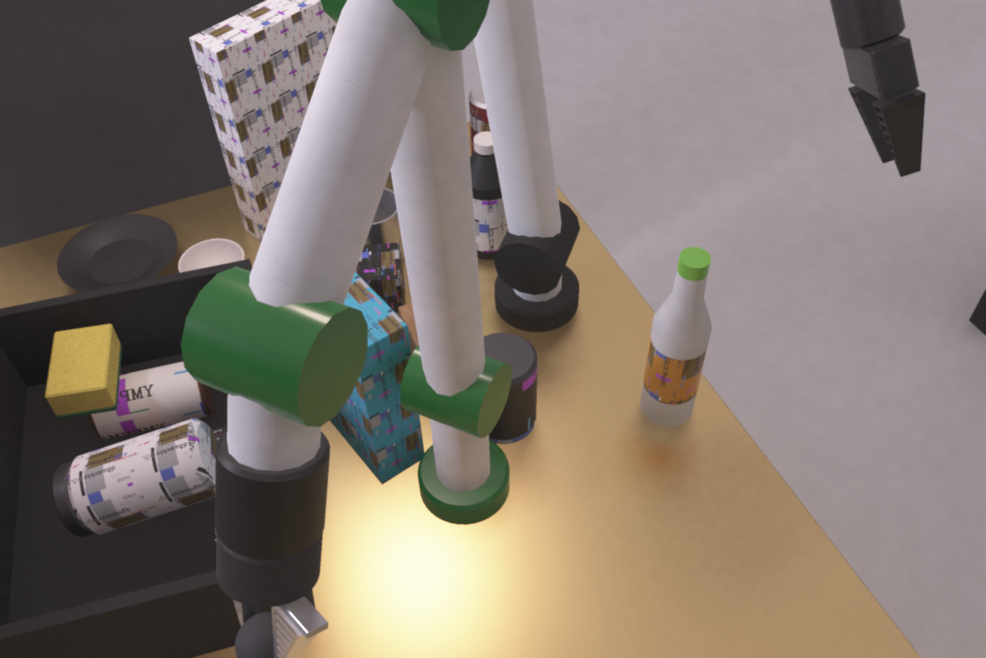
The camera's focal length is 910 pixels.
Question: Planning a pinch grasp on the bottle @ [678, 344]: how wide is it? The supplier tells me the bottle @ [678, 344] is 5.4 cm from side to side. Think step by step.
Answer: True size = 5.4 cm (your figure)
So the width is 5.4 cm.
